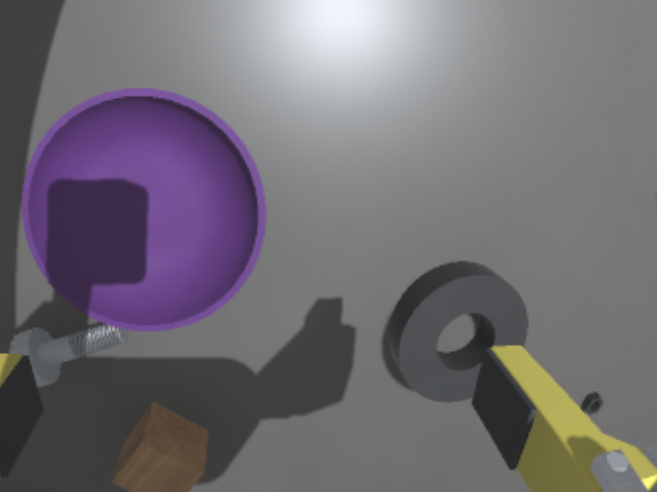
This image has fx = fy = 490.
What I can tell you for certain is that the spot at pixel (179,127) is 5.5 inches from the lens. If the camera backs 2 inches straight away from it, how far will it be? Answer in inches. 7.5 inches
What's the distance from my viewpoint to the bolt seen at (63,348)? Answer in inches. approximately 5.8 inches
